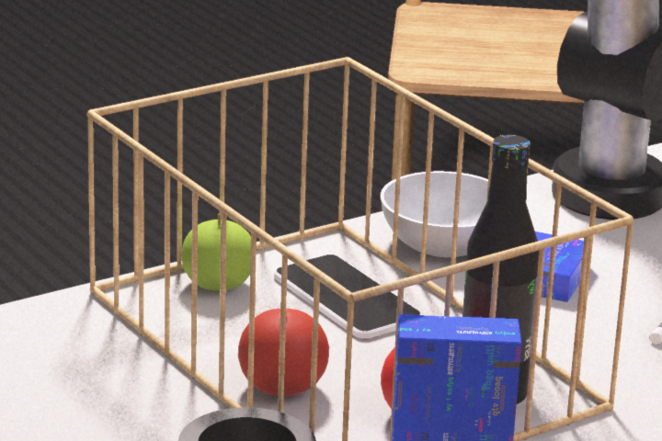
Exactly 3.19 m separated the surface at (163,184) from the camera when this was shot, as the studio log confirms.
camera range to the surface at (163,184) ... 3.19 m
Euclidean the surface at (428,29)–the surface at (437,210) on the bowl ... 1.37 m
